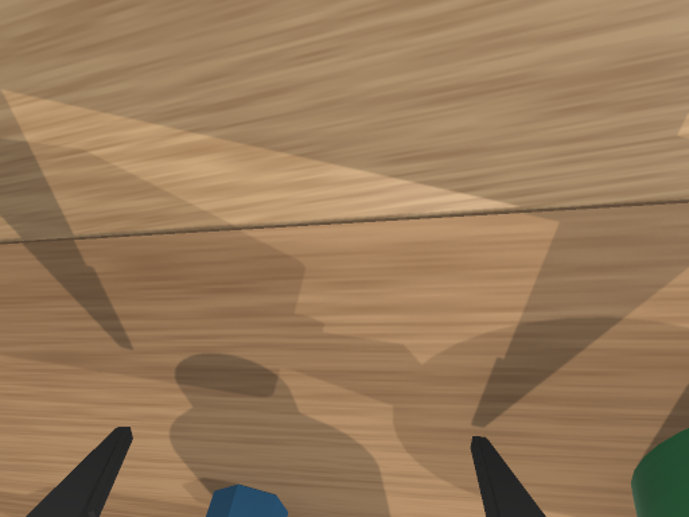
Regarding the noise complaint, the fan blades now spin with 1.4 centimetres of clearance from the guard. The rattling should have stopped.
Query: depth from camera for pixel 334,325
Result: 12.9 centimetres
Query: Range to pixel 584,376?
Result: 12.8 centimetres
